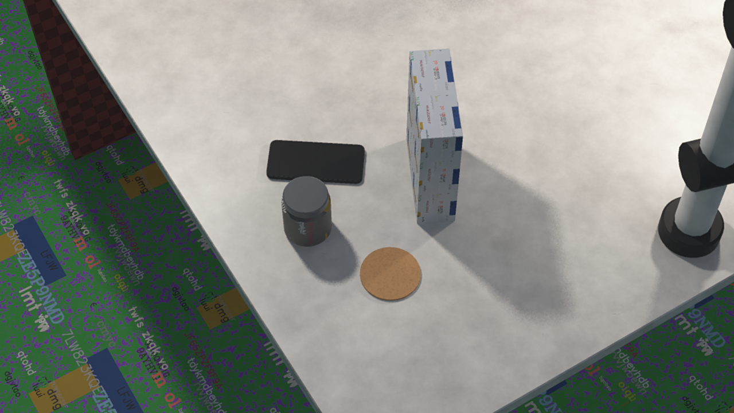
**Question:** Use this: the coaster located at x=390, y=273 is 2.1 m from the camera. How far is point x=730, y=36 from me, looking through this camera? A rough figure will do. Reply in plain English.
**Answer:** The depth is 1.7 m.

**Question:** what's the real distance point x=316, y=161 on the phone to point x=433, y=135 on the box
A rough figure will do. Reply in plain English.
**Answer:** It comes to 0.3 m.

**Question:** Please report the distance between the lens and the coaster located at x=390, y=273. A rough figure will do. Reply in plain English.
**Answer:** Based on your figure, 2.1 m.

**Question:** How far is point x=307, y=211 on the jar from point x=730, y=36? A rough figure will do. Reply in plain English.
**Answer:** Straight line: 0.7 m.

